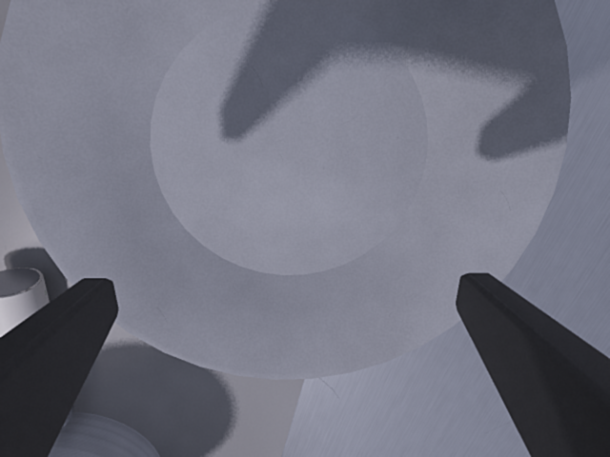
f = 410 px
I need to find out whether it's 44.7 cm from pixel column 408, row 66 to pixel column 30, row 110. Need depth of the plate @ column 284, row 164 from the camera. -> 14.3 cm
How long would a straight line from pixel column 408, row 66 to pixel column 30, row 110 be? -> 11.3 cm
